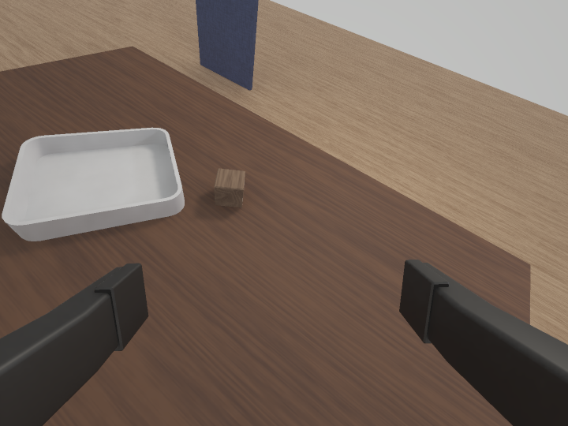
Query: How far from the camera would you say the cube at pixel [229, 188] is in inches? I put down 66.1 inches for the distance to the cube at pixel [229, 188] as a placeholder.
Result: 14.2 inches.
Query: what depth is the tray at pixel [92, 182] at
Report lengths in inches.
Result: 14.7 inches.
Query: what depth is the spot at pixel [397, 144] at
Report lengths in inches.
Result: 85 inches.
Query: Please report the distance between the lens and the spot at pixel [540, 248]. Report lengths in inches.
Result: 64.5 inches.
